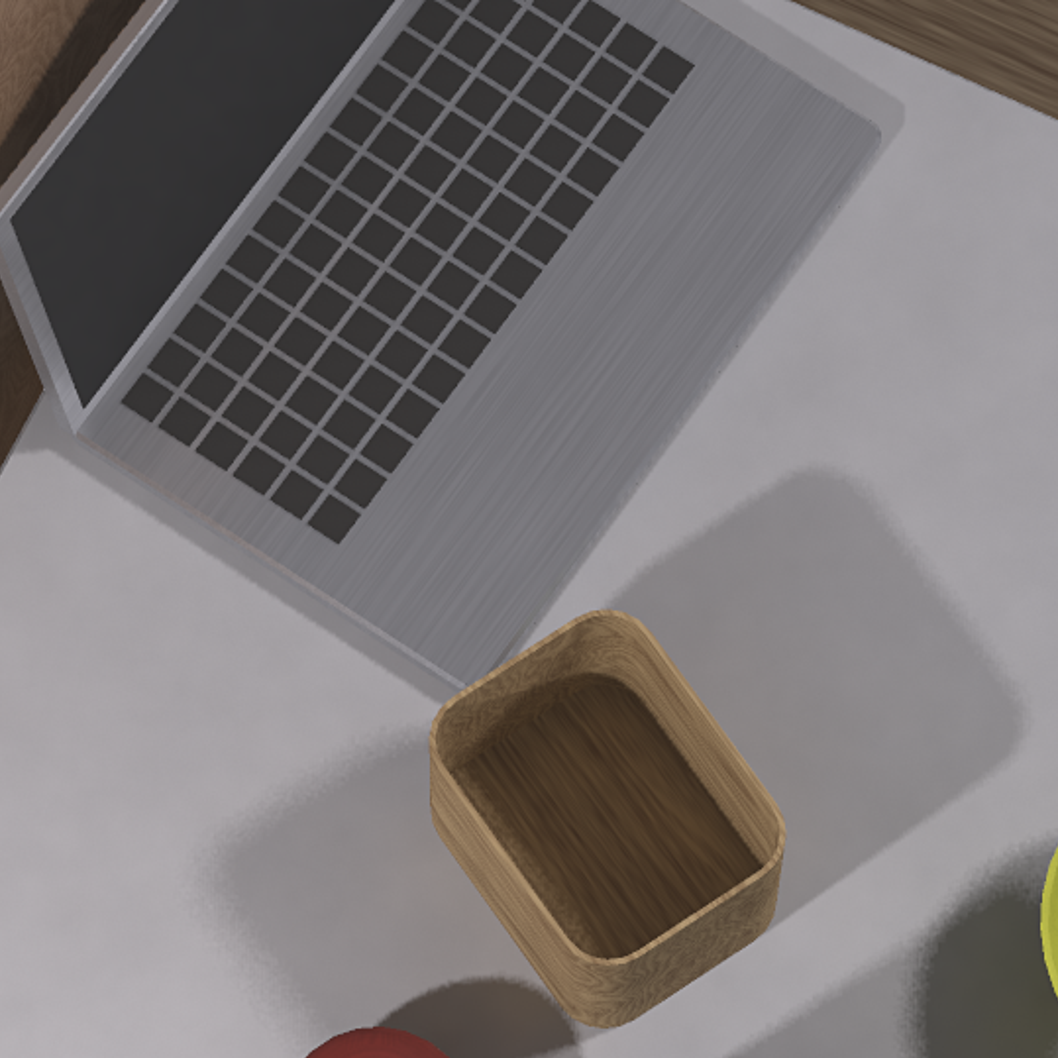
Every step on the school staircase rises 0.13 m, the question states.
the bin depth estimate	2.8 m
